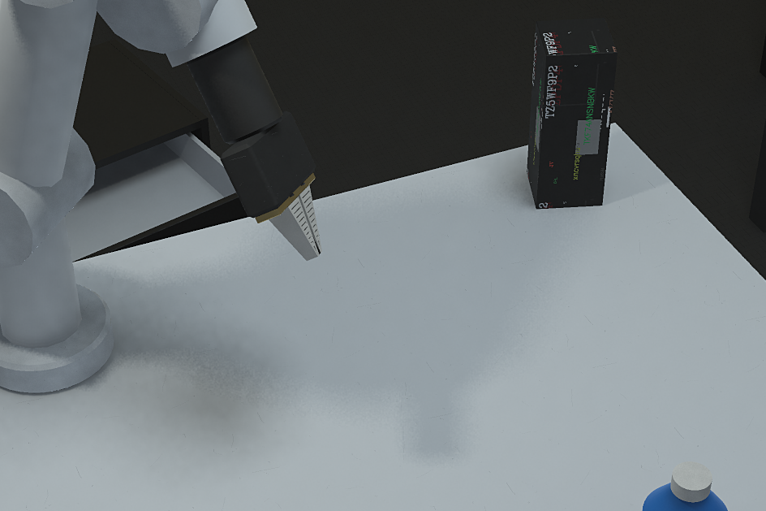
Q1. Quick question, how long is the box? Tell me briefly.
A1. The true length of the box, not its pixel size, is 20 centimetres.

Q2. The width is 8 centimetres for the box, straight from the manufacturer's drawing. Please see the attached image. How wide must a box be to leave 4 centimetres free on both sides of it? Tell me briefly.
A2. That would be 16 centimetres.

